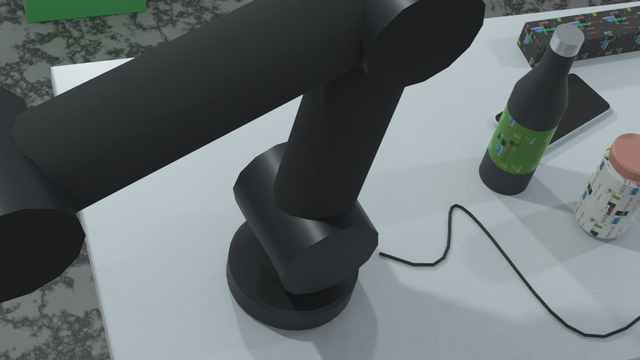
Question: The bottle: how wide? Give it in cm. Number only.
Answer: 5.9

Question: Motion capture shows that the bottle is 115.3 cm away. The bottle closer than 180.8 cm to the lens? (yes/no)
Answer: yes

